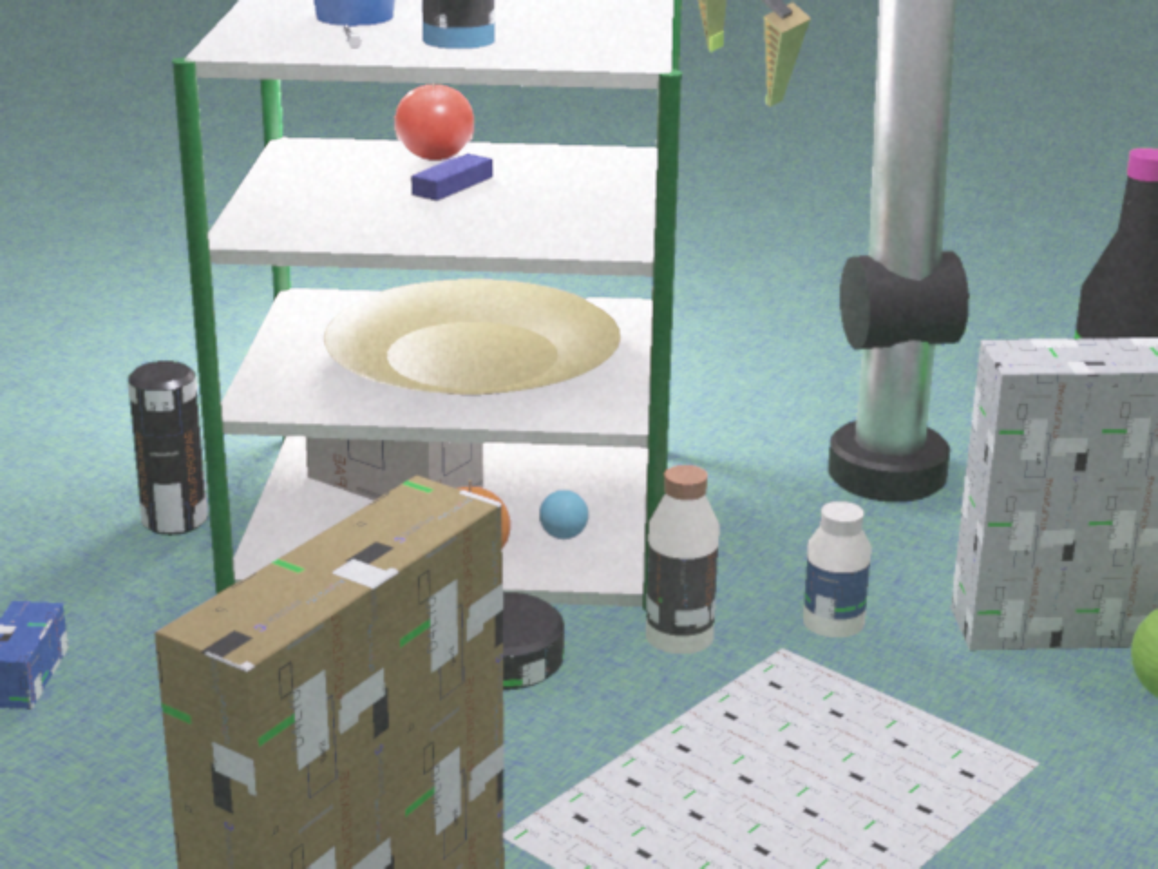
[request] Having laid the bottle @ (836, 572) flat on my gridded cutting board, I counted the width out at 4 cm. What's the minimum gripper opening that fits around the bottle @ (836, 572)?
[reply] 4 cm
